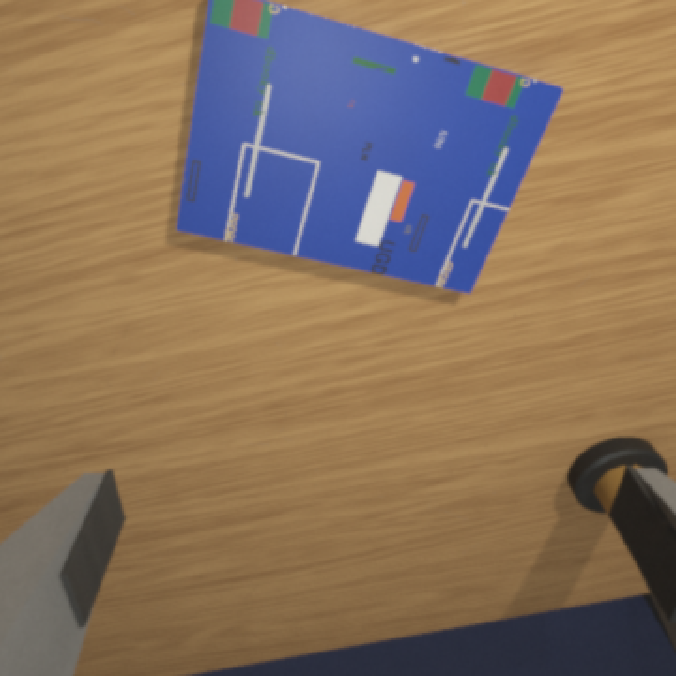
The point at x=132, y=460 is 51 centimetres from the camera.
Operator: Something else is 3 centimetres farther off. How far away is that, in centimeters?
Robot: 54
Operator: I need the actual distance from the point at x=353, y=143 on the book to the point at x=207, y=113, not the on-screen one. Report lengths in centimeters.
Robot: 9.6
